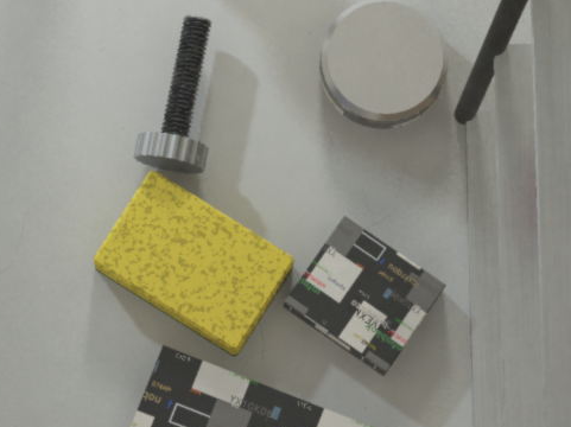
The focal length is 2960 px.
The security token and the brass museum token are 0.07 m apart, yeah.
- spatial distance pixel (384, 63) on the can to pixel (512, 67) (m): 0.19
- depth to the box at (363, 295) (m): 1.95
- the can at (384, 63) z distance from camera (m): 1.97
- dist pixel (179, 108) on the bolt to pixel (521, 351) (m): 0.33
